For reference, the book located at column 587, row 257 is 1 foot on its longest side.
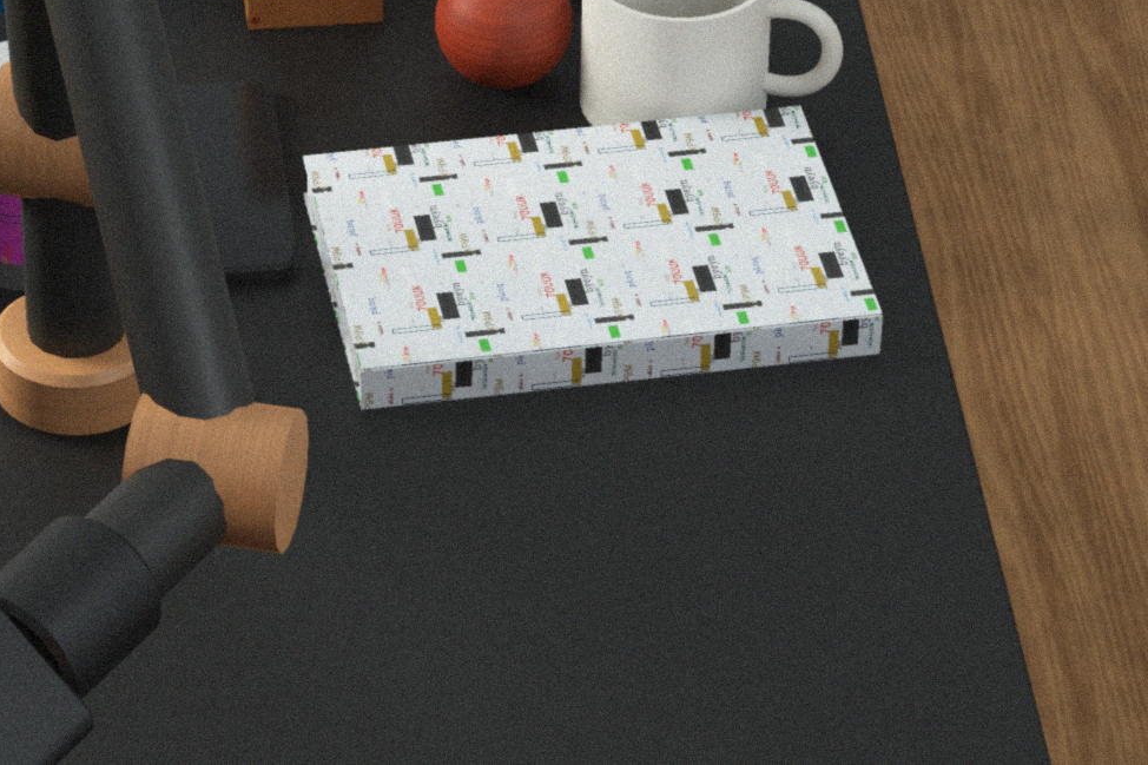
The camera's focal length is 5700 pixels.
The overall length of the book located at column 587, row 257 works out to 1 foot.
